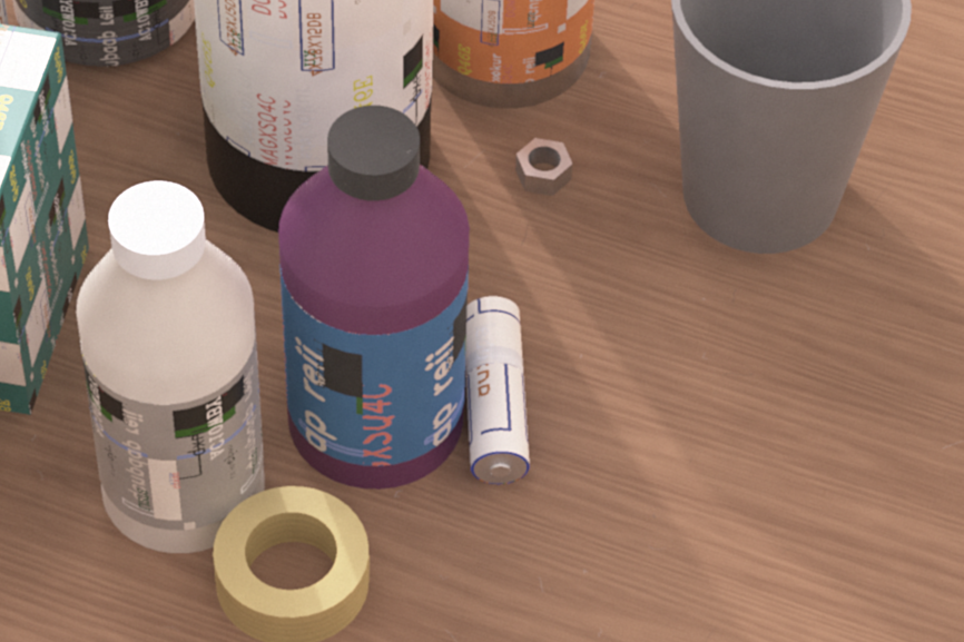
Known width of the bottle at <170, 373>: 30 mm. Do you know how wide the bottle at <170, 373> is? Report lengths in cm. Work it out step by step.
True size ~ 3.0 cm (as stated)
Answer: 3.0 cm
